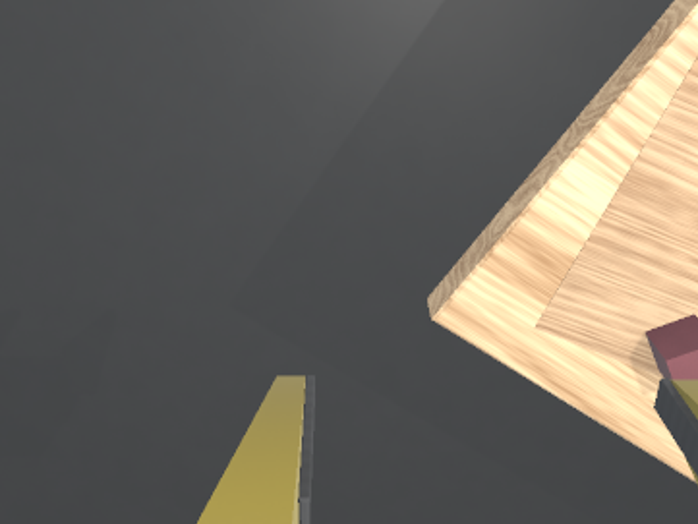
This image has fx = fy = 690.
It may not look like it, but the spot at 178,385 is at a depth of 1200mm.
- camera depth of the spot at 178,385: 1200mm.
